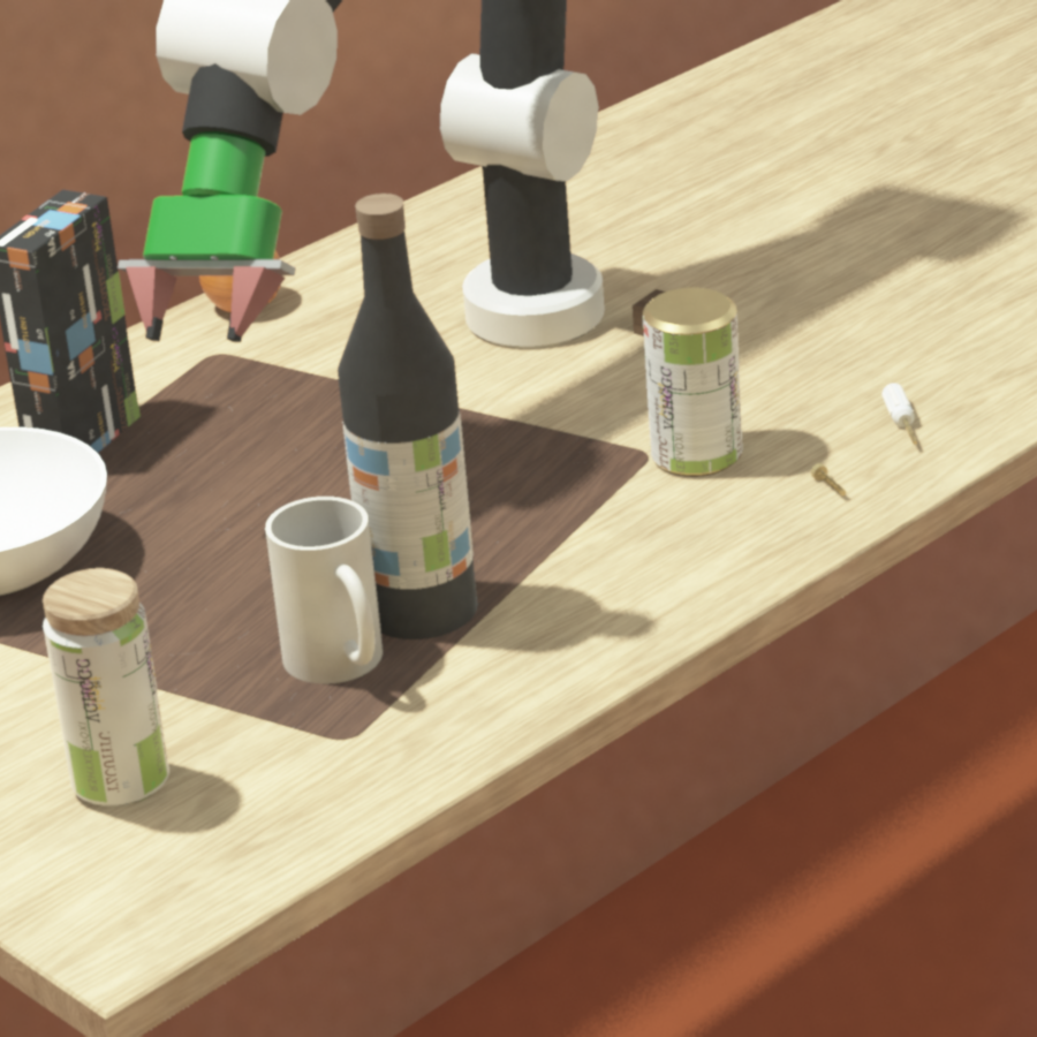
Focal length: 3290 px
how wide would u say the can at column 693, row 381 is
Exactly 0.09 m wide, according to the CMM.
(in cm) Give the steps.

Real span = 9.0 cm (as stated)
Answer: 9.0 cm
